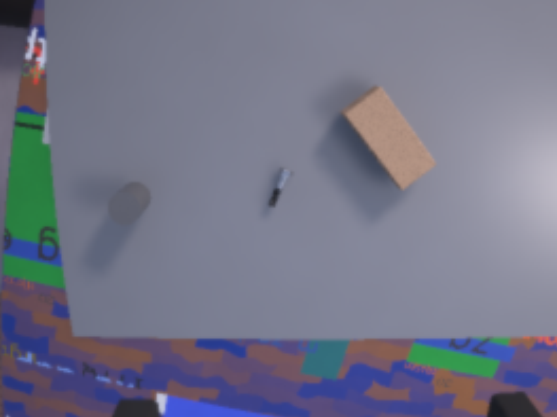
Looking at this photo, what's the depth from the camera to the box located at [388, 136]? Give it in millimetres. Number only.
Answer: 370
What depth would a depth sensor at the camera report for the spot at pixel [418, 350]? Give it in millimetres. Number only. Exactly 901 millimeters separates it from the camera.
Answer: 901
